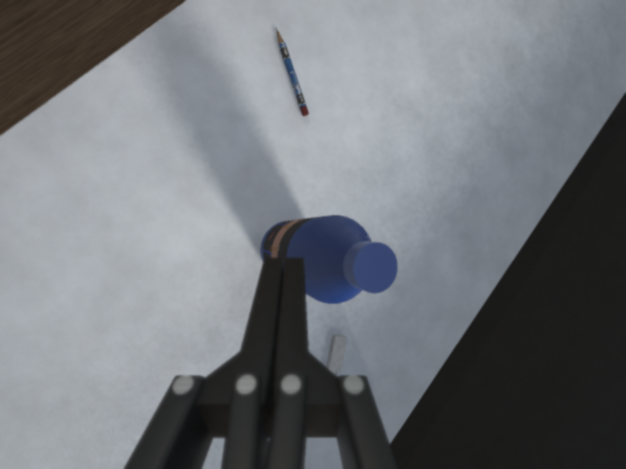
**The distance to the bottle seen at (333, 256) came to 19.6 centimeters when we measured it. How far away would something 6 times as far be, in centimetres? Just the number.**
117.6

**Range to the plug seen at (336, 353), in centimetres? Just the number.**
36.1

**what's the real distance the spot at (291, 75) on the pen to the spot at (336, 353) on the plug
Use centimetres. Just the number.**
32.3

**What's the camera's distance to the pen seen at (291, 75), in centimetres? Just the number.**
34

